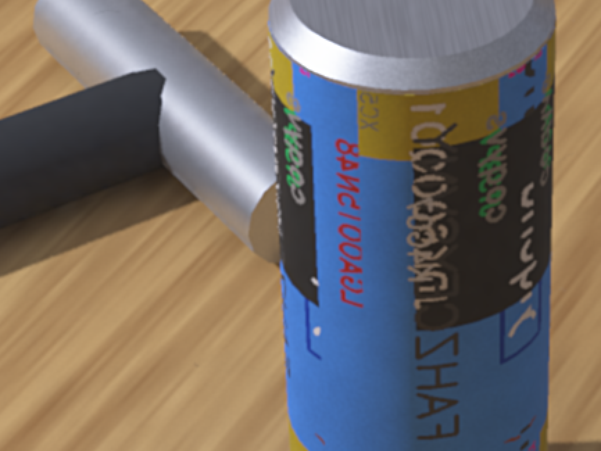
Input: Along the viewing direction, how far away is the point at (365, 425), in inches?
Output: ~21.2 inches
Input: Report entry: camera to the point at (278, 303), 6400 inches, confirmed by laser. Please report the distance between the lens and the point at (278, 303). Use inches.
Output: About 25.6 inches, going by the photo. Is 6400 inches a typo?
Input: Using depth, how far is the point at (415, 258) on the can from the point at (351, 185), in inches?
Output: ~0.8 inches
